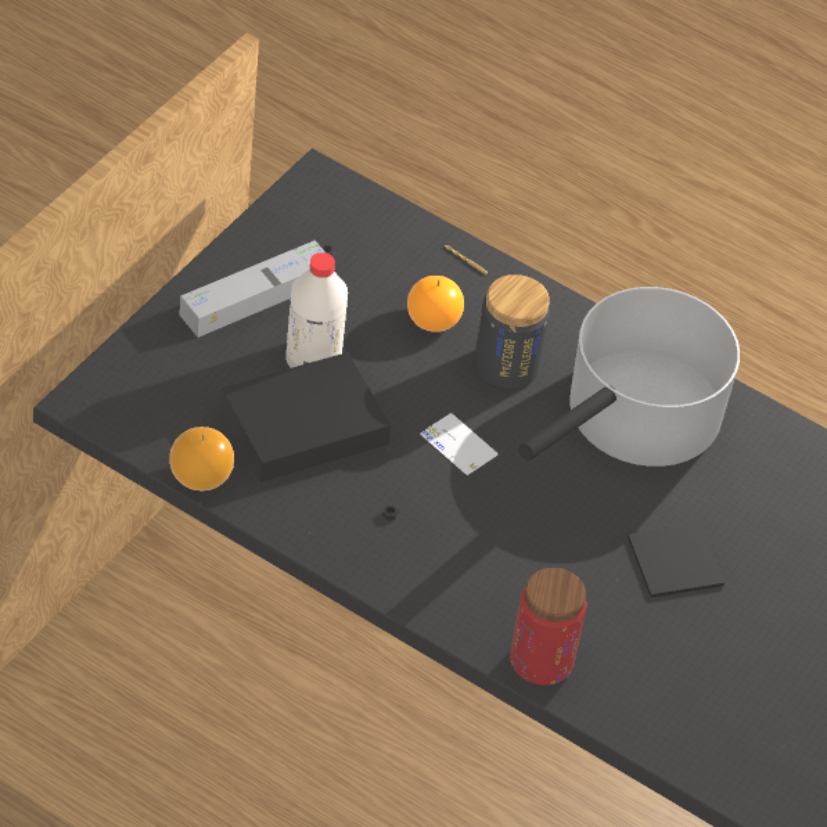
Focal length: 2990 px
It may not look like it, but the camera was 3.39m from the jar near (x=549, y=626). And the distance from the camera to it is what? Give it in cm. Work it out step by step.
Distance from the camera ≈ 339.0 cm (as stated)
There's nothing to calculate: the depth is 339.0 cm.
